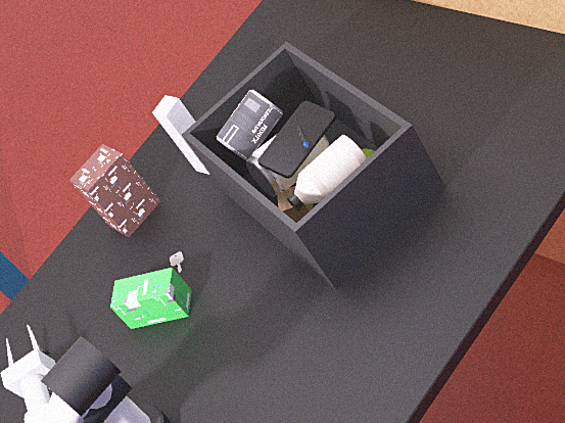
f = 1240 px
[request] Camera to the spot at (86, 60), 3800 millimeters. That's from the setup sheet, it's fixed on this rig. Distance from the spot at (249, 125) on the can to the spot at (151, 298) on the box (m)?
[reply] 0.3 m
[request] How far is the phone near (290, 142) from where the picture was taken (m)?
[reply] 1.86 m
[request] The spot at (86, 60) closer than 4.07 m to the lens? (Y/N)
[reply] Y
